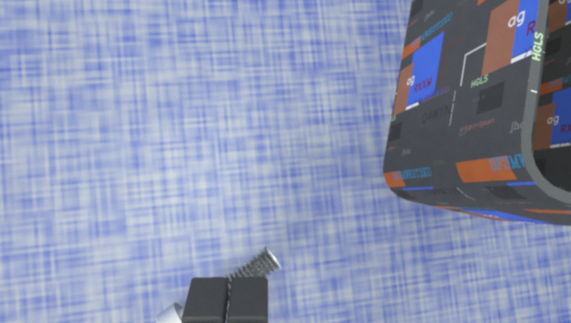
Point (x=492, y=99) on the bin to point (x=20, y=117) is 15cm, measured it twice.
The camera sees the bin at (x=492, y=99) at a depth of 10cm.
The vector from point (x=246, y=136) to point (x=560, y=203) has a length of 10cm.
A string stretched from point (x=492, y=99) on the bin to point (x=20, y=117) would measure 15cm.
